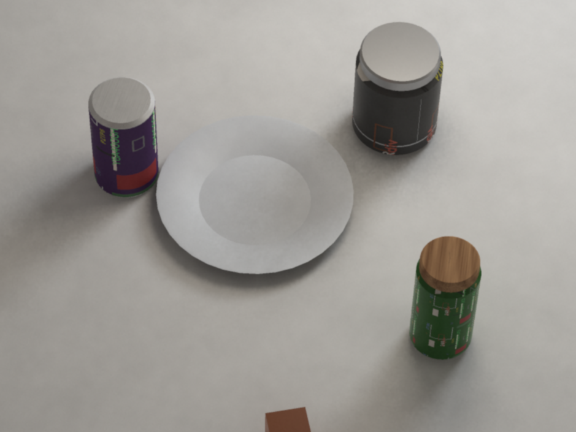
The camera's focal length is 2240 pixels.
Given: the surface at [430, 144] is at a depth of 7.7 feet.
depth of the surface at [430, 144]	7.7 feet
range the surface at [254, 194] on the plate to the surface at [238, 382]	0.7 feet
